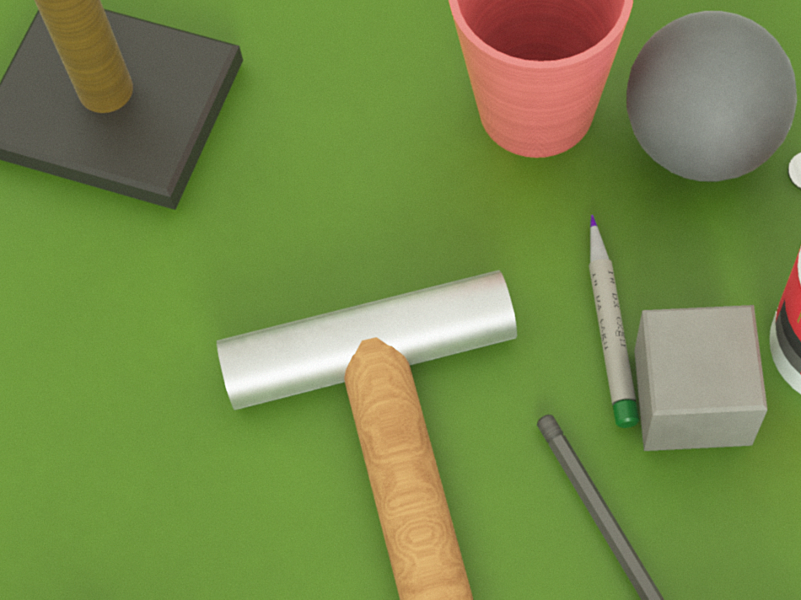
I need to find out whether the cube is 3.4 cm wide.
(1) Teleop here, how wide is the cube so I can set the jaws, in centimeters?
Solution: approximately 4.6 cm
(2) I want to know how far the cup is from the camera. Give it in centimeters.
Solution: approximately 59.2 cm
